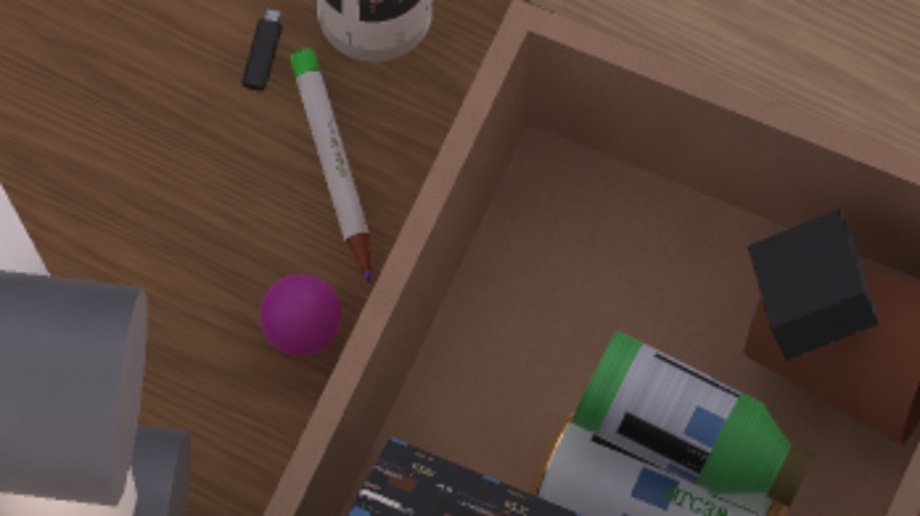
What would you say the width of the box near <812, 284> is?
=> 0.05 m
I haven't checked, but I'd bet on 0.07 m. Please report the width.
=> 0.05 m
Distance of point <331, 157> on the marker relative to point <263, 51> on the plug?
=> 0.07 m
